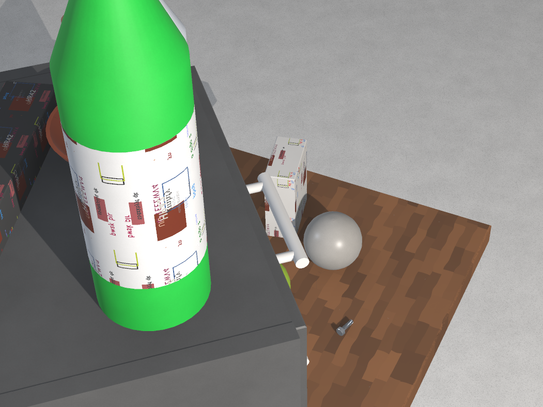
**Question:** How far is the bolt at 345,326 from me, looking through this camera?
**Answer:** 1159 millimeters

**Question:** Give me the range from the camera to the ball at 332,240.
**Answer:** 1183 millimeters

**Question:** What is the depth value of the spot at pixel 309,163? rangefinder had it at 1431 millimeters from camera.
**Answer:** 1431 millimeters

